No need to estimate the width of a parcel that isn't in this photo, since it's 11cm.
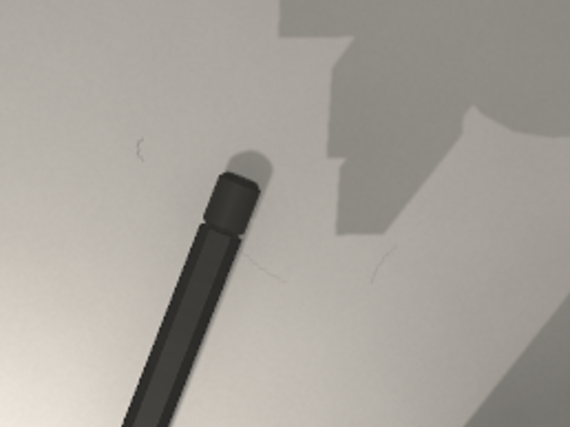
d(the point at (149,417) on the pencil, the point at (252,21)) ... 6.4cm
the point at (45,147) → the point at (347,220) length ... 4.9cm
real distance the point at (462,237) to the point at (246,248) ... 3.5cm
